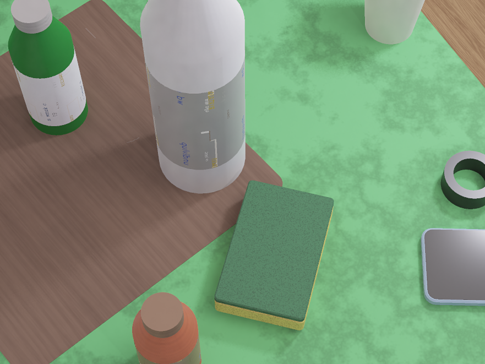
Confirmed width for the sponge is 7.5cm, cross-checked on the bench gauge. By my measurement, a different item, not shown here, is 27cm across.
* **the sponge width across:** 7.5cm.
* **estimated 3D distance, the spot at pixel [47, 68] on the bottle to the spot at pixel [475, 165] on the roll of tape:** 37.5cm.
